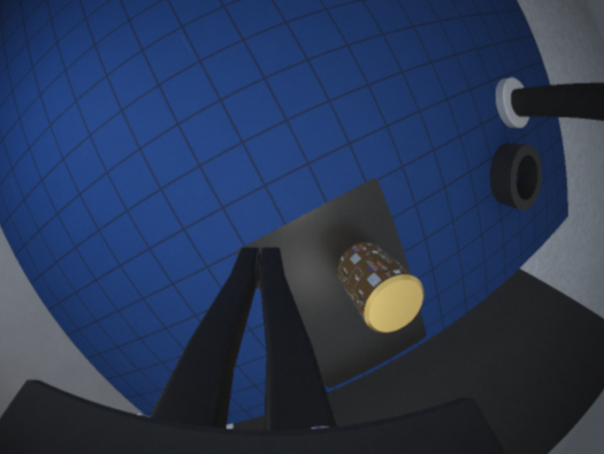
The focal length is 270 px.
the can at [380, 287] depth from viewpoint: 25.9 cm
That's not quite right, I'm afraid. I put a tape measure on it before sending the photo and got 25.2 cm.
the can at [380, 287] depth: 25.2 cm
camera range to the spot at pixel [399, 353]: 43 cm
